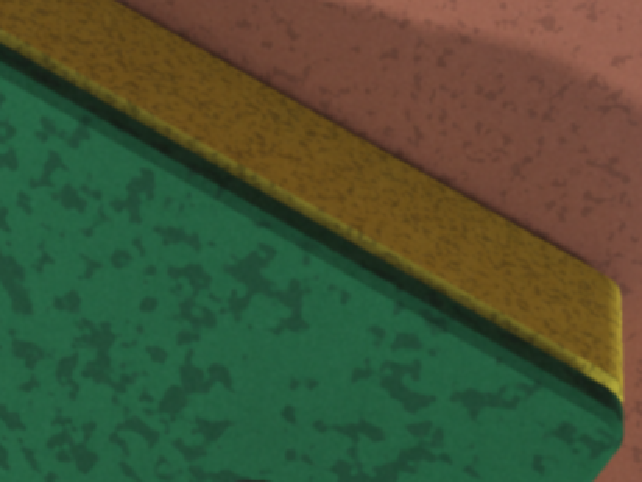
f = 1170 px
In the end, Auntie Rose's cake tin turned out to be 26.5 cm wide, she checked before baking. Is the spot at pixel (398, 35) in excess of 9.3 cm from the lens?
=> Yes
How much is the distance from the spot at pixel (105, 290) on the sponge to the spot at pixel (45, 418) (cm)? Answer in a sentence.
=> The direct distance between the spot at pixel (105, 290) on the sponge and the spot at pixel (45, 418) works out to 1.8 cm.
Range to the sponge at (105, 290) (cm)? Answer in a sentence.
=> Relative to the camera, the sponge at (105, 290) sits at a depth of 11.9 cm.
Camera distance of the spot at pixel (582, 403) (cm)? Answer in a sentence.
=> In camera coordinates, the spot at pixel (582, 403) has a depth of 11.2 cm.
